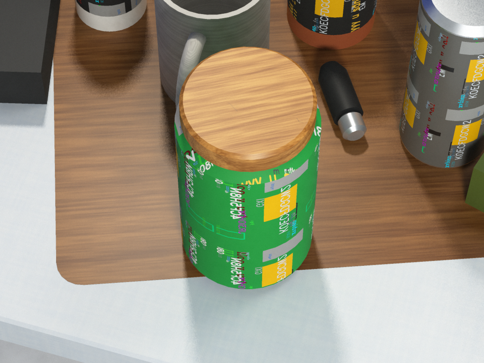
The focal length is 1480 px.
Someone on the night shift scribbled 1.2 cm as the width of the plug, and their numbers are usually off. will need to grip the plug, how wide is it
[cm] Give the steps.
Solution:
Distance from the camera ≈ 88.3 cm
Edge pixels: (327, 106), (356, 95)
Apparent size = √((356 - 327)² + (106 - 95)²) = 31 px
Physical size = distance from the camera · apparent size / focal length = 88.3 · 31 / 1480 = 1.8 cm
